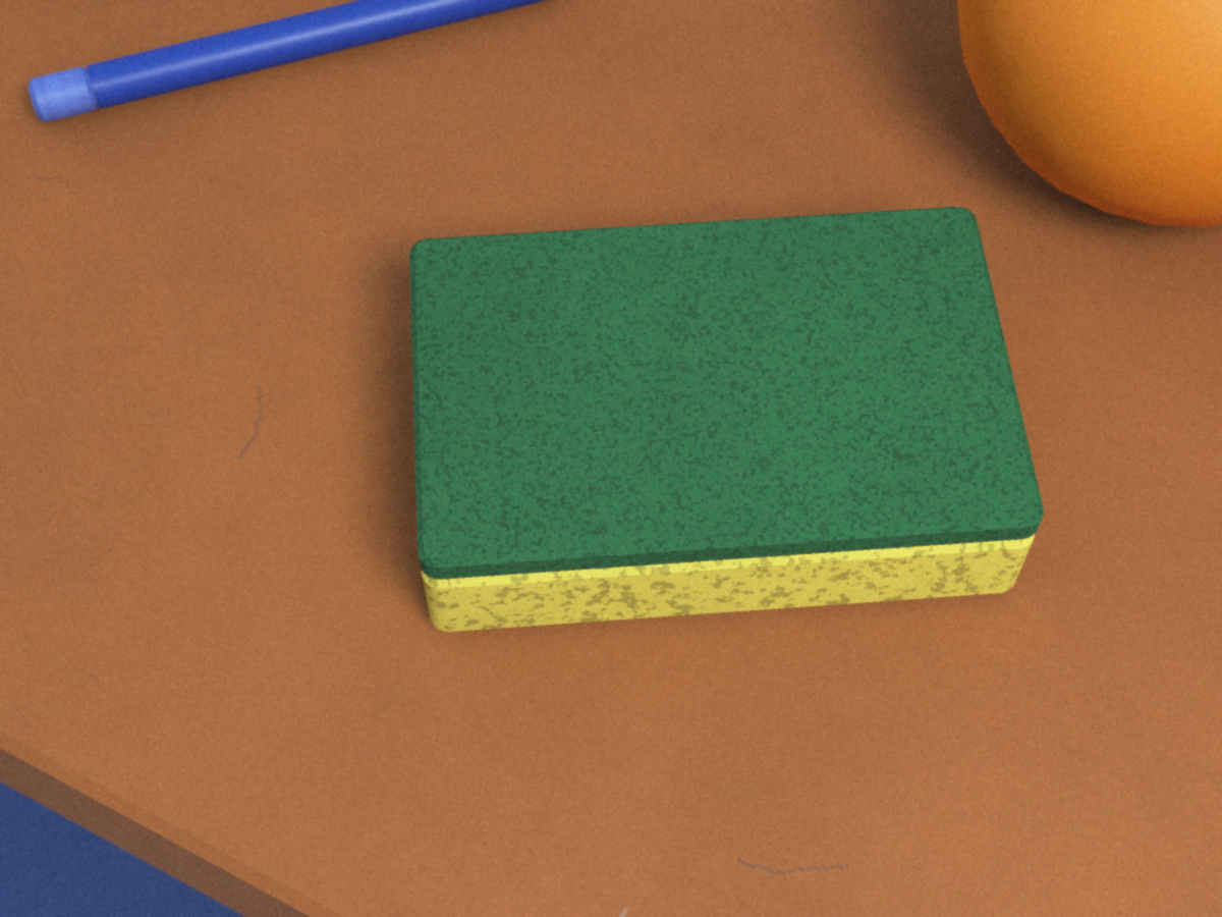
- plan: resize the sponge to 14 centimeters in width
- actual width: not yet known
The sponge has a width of 7 centimeters.
